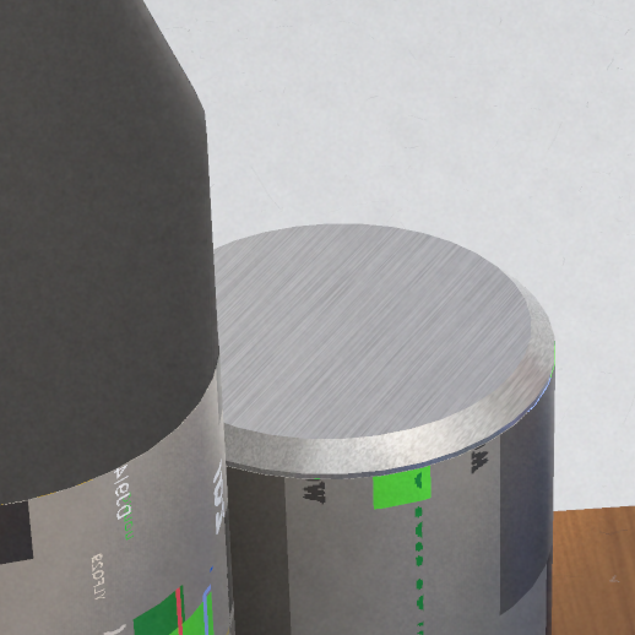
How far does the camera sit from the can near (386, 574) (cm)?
54.2
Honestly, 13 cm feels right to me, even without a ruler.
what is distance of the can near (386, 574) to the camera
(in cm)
54.2
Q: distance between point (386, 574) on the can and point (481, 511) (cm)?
1.9
